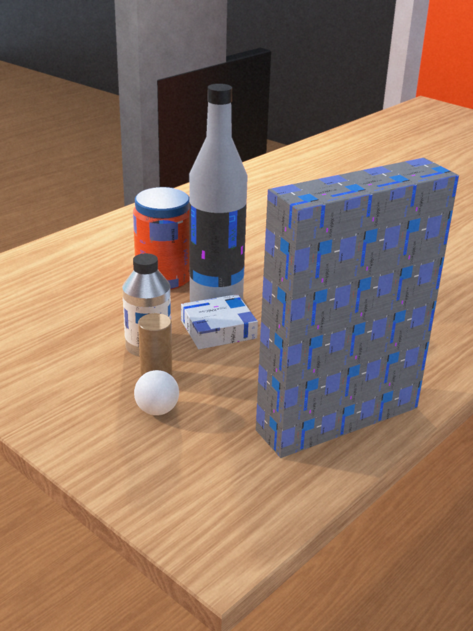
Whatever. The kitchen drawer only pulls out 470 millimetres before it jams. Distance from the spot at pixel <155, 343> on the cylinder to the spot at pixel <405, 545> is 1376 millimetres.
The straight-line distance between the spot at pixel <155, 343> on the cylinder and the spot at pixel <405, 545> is 1376 millimetres.
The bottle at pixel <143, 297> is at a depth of 1091 millimetres.
